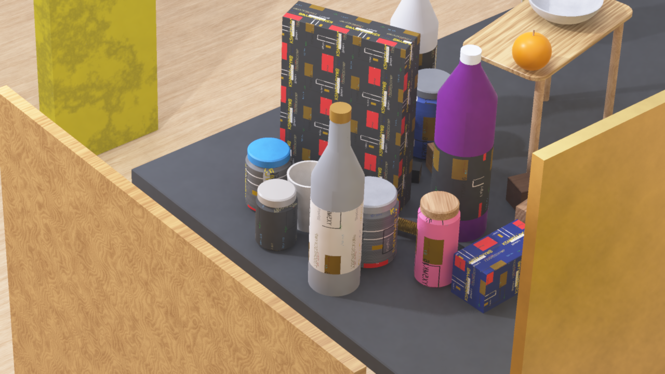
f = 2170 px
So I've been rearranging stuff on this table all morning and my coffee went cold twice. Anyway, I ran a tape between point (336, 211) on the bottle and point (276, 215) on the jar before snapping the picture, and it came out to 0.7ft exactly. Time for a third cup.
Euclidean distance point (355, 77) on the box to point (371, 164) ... 0.7ft
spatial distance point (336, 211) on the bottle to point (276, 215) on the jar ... 0.7ft
